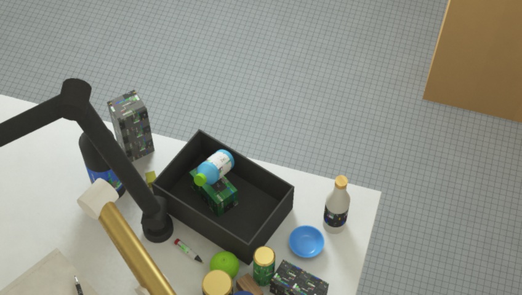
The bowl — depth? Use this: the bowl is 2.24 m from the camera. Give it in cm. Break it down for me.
Depth = 224.0 cm (given)
There's nothing to calculate: the depth is 224.0 cm.
